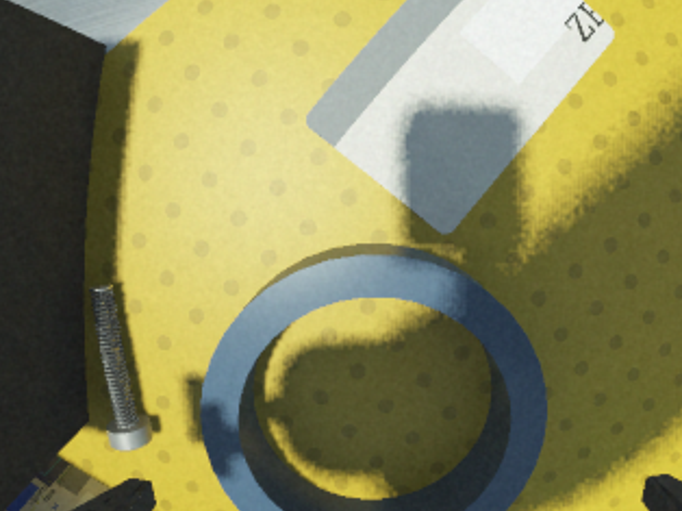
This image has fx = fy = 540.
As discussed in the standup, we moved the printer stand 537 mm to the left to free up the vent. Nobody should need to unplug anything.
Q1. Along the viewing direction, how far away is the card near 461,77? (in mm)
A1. 148

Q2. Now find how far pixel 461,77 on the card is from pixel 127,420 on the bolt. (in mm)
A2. 145

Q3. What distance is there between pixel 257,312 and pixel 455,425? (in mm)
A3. 76

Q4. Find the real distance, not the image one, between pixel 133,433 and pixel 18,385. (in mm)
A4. 43

